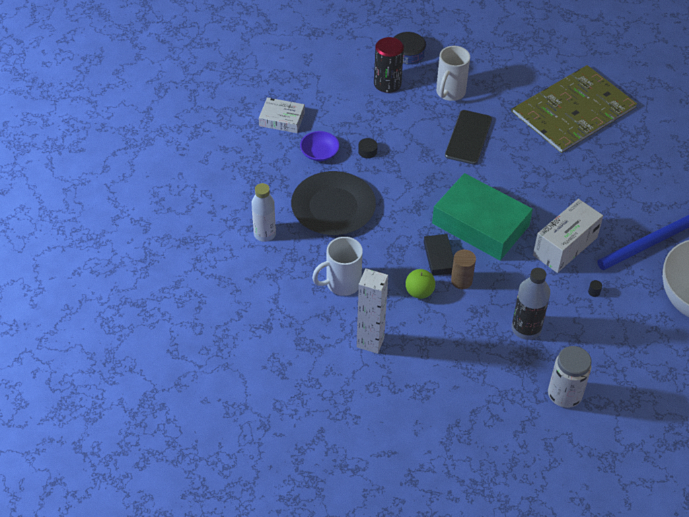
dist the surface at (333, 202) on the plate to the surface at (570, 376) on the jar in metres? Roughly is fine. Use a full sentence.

The 3D distance between the surface at (333, 202) on the plate and the surface at (570, 376) on the jar comes to 0.7 m.

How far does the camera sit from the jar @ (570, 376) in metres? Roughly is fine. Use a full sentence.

The distance from the camera to the jar @ (570, 376) is 2.3 m.

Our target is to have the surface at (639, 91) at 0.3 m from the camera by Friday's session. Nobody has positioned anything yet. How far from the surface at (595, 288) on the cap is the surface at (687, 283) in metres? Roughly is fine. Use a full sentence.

A string stretched from the surface at (595, 288) on the cap to the surface at (687, 283) would measure 0.2 m.

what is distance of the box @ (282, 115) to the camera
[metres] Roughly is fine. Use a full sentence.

Seen from the camera, the box @ (282, 115) lies at a depth of 2.8 m.

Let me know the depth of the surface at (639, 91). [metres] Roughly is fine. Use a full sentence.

Seen from the camera, the surface at (639, 91) lies at a depth of 2.9 m.

